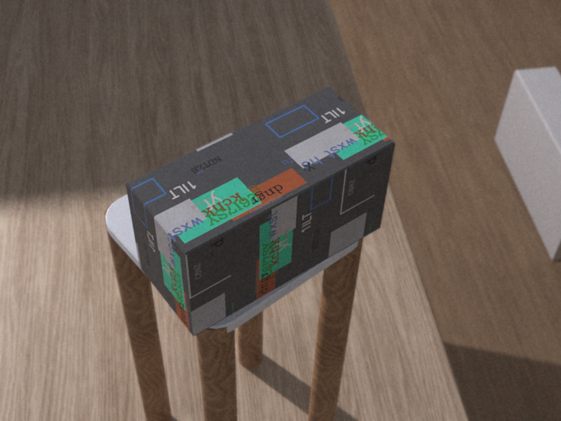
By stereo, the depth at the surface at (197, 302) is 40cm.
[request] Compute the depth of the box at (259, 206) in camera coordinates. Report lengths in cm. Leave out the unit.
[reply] 39
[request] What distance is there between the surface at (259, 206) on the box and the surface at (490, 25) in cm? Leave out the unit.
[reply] 230
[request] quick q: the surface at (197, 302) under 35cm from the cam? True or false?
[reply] false
